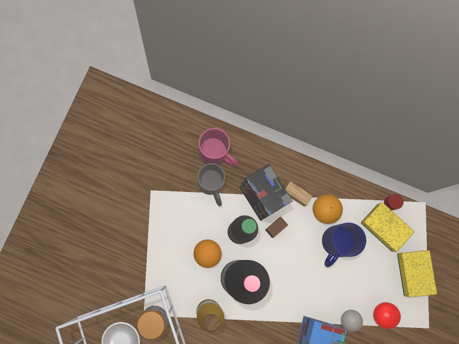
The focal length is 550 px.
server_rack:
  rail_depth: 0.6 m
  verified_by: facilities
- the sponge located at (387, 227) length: 0.11 m
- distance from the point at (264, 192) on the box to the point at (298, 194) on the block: 0.16 m
